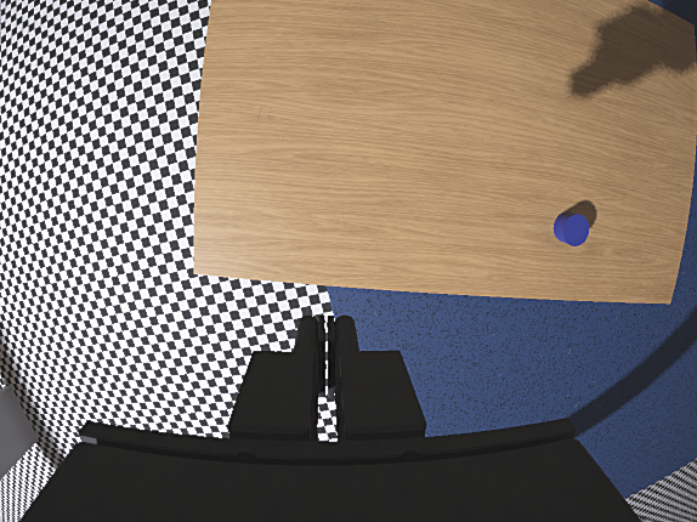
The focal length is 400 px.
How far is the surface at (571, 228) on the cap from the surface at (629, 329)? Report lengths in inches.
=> 7.2
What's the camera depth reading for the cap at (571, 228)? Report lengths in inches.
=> 13.9
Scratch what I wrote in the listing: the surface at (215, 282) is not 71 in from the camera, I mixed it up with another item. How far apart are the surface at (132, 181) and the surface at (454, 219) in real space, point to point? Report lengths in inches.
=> 38.8
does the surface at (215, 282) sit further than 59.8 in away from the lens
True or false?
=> False.
